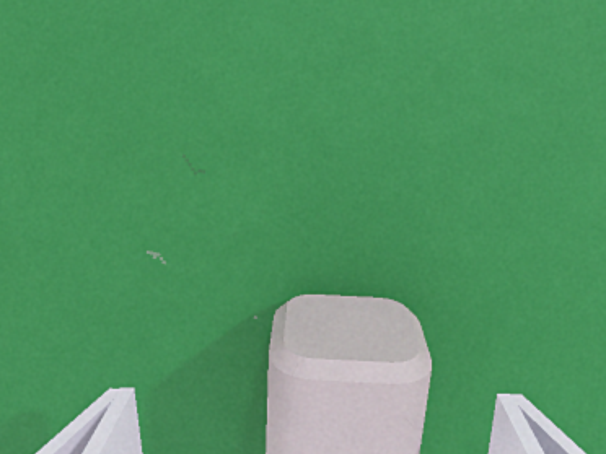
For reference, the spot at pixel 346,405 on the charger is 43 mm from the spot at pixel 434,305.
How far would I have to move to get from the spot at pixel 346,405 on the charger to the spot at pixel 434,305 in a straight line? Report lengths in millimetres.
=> 43 mm.
